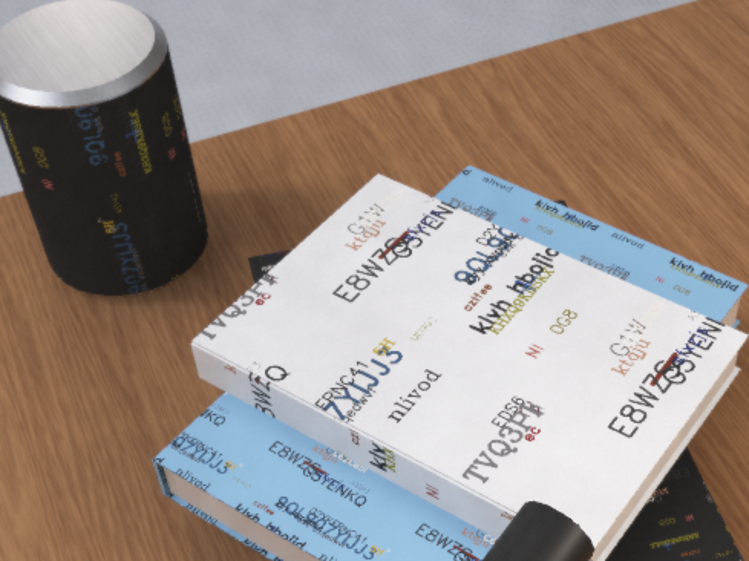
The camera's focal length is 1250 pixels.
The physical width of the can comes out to 7 cm.
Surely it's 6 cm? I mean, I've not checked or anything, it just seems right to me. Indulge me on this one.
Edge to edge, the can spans 7 cm.
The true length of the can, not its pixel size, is 12 cm.
